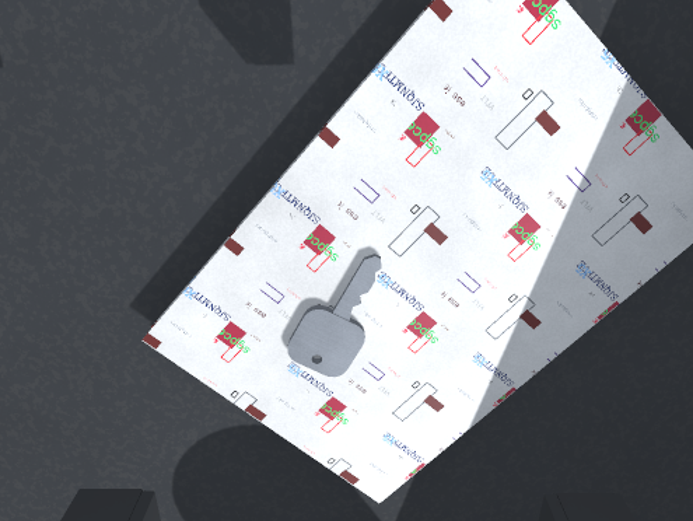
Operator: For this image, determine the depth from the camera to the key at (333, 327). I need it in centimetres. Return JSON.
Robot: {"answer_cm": 18.5}
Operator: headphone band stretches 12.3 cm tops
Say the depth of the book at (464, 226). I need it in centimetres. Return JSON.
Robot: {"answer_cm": 17.5}
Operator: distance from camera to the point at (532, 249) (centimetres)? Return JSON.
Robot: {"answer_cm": 17.9}
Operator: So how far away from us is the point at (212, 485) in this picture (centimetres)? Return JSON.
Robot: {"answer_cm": 23}
